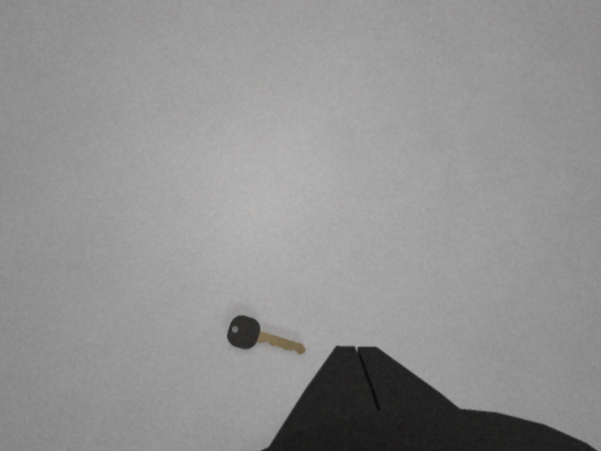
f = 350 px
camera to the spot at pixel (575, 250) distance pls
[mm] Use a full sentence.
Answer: The camera sees the spot at pixel (575, 250) at a depth of 275 mm.
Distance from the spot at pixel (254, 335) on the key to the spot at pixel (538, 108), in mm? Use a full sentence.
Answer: Measured point to point, the spot at pixel (254, 335) on the key and the spot at pixel (538, 108) are 301 mm apart.
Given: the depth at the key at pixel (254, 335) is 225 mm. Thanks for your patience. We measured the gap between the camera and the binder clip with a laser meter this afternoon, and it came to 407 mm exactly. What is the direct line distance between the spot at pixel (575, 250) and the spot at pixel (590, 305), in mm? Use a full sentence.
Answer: Measured in 3D, the distance from the spot at pixel (575, 250) to the spot at pixel (590, 305) is 42 mm.
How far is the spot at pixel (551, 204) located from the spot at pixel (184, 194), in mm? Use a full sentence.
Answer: The segment joining the spot at pixel (551, 204) and the spot at pixel (184, 194) has a length of 284 mm.
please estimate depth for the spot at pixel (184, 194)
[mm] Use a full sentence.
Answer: The spot at pixel (184, 194) is at a depth of 246 mm.
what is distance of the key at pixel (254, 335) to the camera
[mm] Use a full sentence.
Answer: The key at pixel (254, 335) has a depth from the camera of 225 mm.
